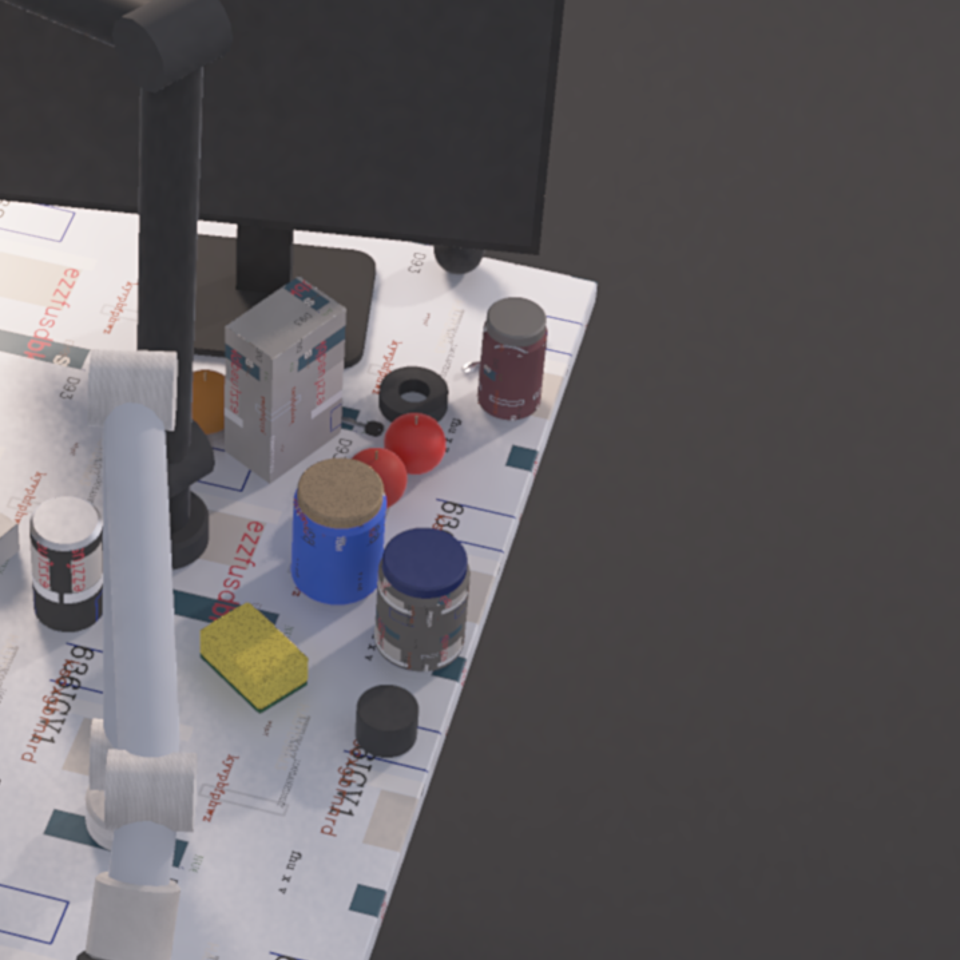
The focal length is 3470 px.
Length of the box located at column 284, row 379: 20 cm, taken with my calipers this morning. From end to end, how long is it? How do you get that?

Real span = 20.0 cm (as stated)
No estimate is needed, so the answer is 20.0 cm.
